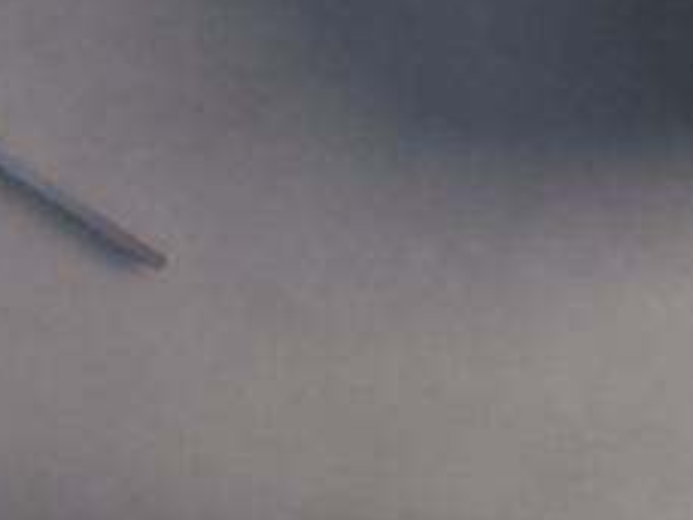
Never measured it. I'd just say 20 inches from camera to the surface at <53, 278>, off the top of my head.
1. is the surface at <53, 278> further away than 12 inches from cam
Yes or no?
No
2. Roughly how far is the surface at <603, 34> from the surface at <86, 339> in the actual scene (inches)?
That's roughly 3 inches.
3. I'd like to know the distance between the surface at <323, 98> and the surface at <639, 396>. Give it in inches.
I'd say 3 inches.
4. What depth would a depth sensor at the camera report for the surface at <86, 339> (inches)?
5 inches from the camera.
